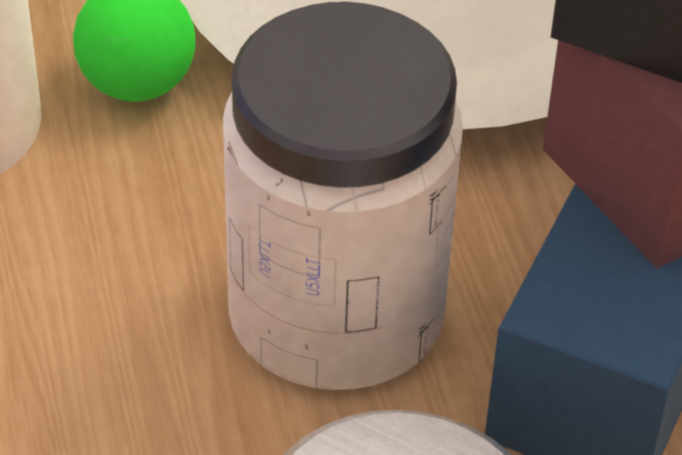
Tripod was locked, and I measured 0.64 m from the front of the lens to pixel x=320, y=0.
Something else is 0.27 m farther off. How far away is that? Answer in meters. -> That comes to 0.91 m.
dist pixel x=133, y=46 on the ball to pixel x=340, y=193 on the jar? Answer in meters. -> I get 0.126 m.
